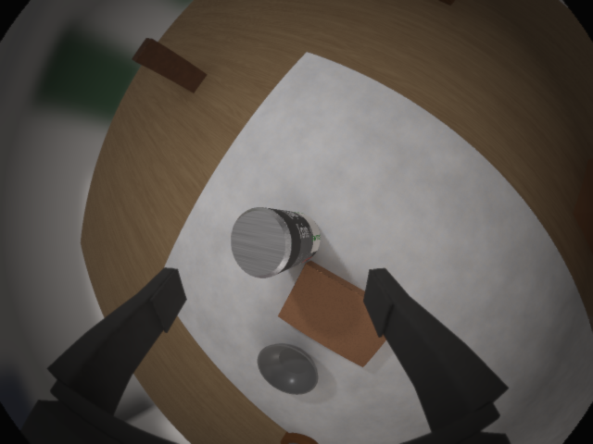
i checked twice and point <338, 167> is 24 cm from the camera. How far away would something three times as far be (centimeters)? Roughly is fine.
72 cm
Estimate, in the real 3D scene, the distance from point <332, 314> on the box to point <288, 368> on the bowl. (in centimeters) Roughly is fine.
12 cm
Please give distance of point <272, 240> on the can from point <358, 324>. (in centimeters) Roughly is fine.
13 cm
